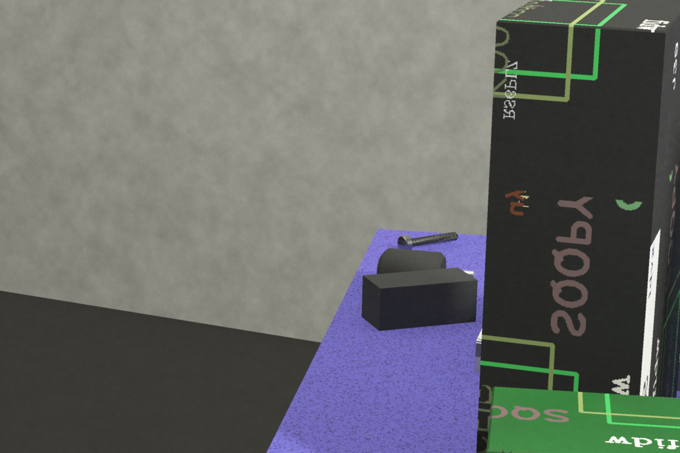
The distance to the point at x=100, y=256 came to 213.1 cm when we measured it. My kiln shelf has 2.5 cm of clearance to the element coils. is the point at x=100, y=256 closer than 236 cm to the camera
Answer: yes
